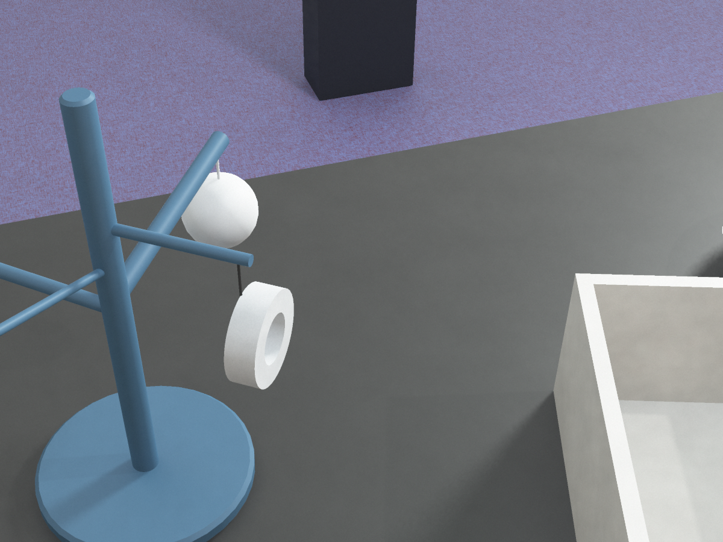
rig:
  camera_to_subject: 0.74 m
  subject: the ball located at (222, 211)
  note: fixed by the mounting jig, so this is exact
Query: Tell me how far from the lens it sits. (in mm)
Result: 740 millimeters.
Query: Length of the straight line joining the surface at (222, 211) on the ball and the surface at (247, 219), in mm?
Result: 22 millimeters.
